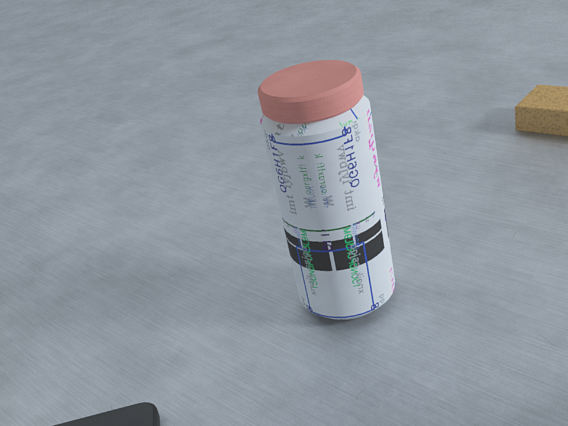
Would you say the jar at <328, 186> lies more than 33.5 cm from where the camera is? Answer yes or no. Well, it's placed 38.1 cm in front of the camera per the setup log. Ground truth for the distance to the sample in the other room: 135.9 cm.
Yes.

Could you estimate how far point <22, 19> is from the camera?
Approx. 145 cm.

